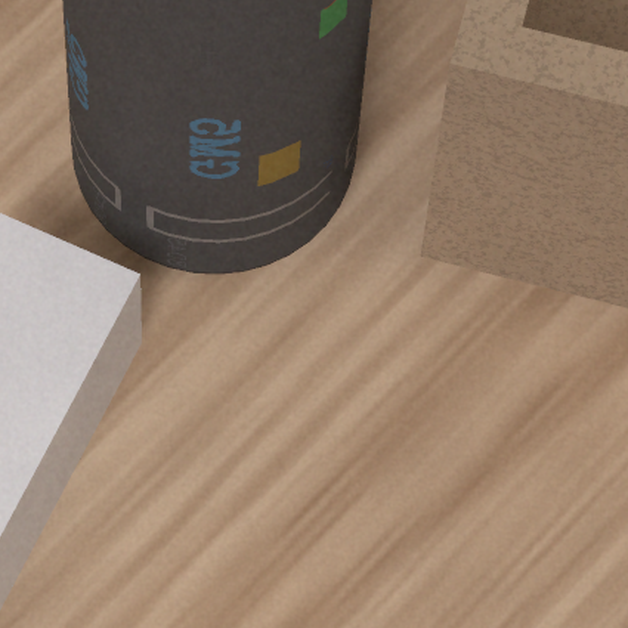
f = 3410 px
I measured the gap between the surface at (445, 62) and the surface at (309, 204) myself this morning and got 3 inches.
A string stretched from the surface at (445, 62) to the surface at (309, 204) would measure 3 inches.
